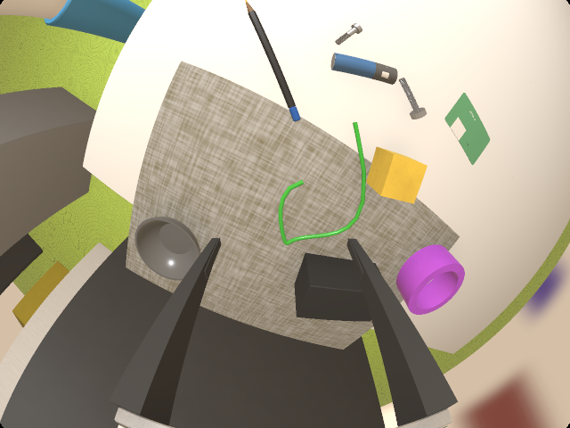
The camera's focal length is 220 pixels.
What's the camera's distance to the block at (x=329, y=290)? 222mm
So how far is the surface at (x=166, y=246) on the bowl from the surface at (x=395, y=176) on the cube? 285mm
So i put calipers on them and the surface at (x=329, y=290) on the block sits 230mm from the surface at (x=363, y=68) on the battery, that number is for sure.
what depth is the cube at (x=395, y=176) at 190mm
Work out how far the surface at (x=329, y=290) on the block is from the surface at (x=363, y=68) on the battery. 230mm
